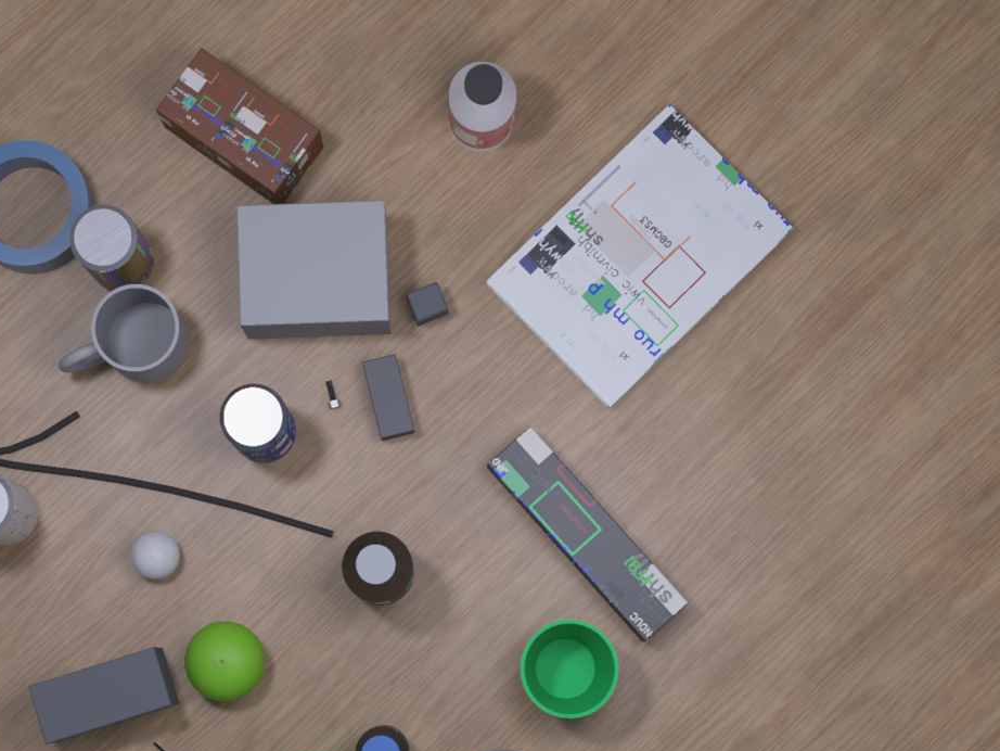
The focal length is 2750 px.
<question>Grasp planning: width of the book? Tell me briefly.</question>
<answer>The book: about 0.5 ft.</answer>
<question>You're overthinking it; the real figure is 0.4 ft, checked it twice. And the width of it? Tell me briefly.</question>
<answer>0.4 ft wide.</answer>
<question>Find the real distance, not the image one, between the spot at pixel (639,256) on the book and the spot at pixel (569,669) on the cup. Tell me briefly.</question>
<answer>1 ft</answer>
